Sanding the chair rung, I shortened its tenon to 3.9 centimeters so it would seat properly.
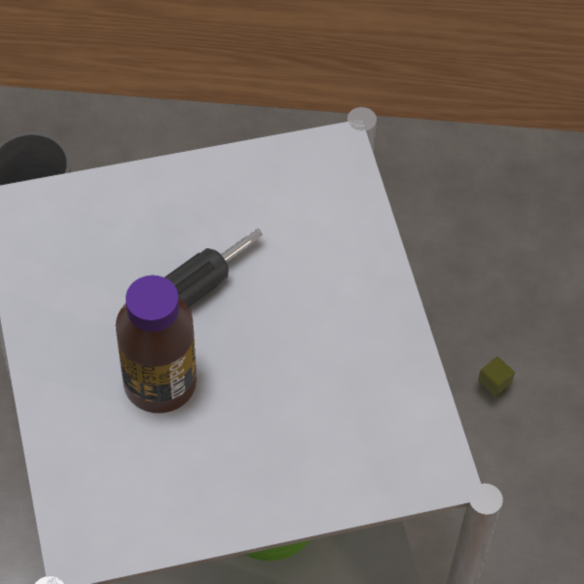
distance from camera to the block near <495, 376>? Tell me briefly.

136 centimeters or so.

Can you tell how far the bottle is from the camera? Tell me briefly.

Approximately 98.4 centimeters.

